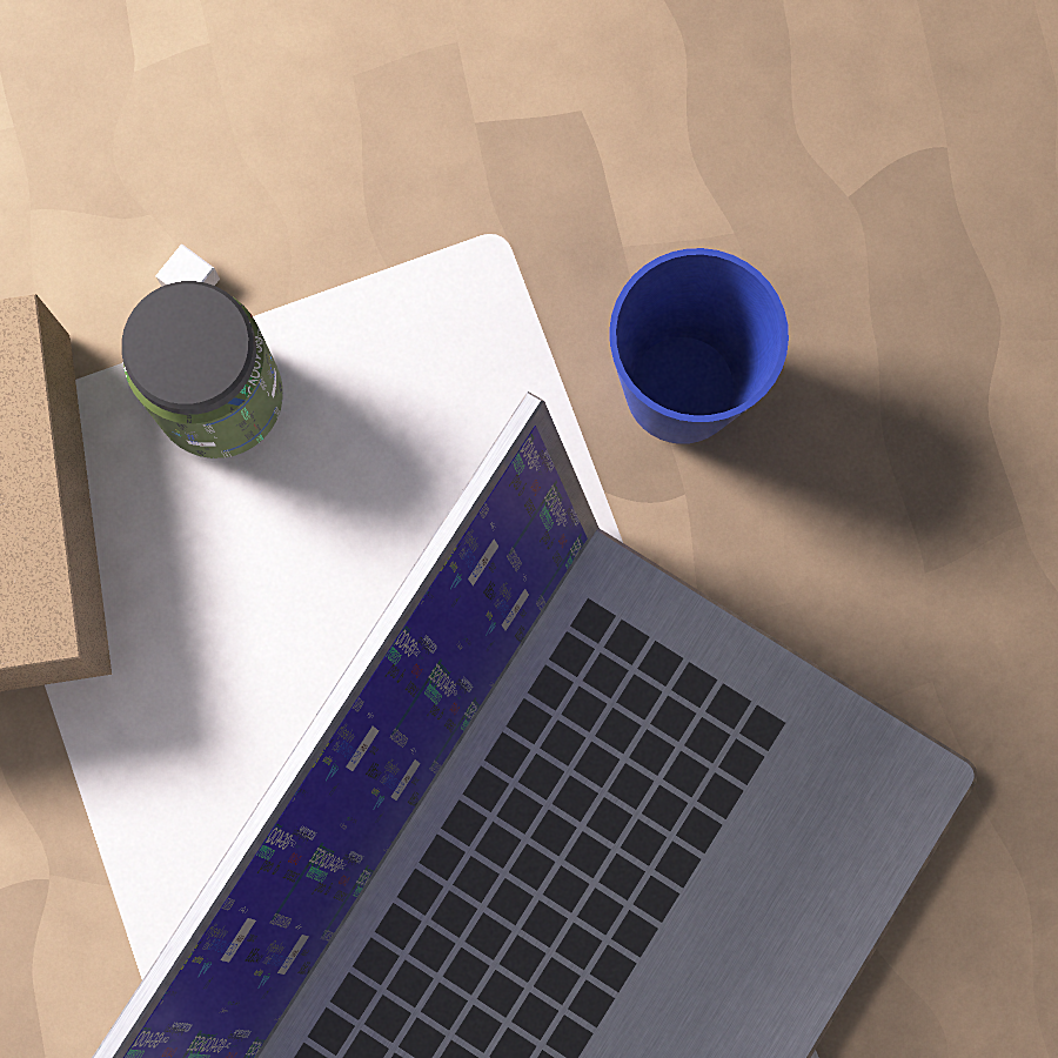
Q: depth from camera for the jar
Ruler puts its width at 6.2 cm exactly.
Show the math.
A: True size = 6.2 cm (your figure)
Edges: (140, 400), (263, 338)
Apparent size = √((263 - 140)² + (400 - 338)²) = 138 px
Focal length ≈ 2180 px
Depth = focal length · true size / apparent size = 2180 · 6.2 / 138 = 97.9 cm
